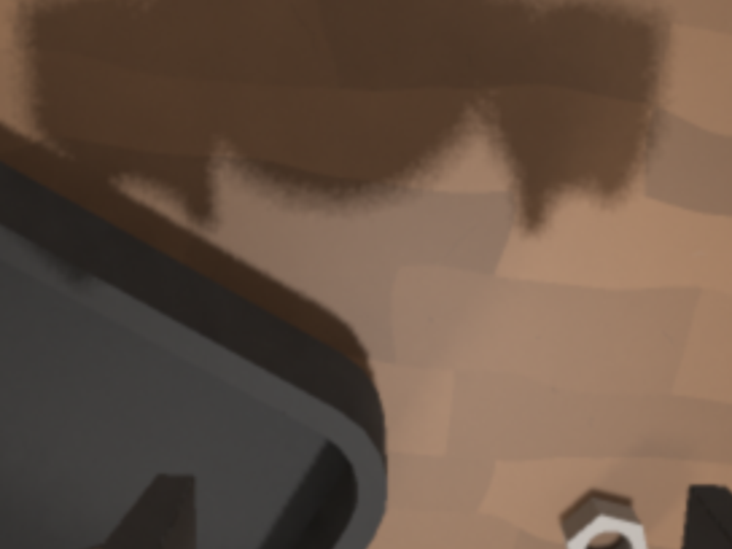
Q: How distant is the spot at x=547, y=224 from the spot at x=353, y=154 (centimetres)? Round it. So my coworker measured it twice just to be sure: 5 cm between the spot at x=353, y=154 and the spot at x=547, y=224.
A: 5 cm
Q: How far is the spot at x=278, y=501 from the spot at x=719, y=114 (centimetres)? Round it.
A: 15 cm
